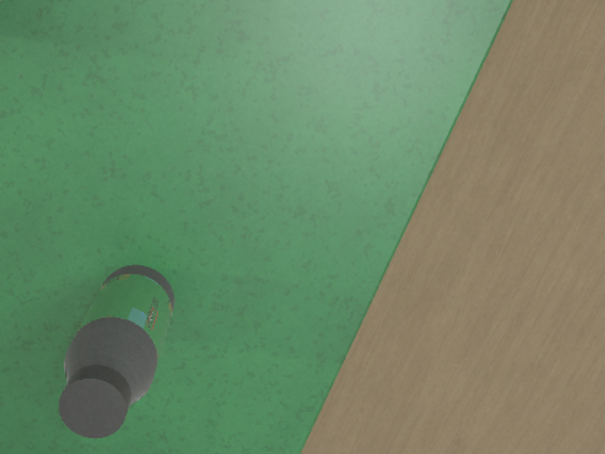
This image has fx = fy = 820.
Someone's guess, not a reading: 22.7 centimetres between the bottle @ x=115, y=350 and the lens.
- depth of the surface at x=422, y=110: 44.9 centimetres
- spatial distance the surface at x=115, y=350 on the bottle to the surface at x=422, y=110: 20.7 centimetres
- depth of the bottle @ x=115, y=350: 37.6 centimetres
